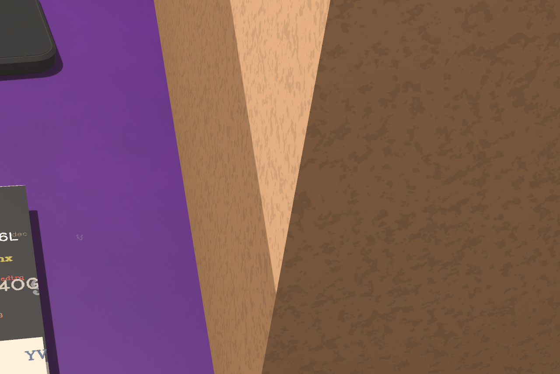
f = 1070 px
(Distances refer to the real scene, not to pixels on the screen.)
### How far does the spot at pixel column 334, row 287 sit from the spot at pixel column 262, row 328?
approximately 0.02 m

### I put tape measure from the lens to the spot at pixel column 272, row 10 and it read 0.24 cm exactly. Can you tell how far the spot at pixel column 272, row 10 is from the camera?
That 0.24 cm doesn't fit this picture. I'd estimate 0.24 m.

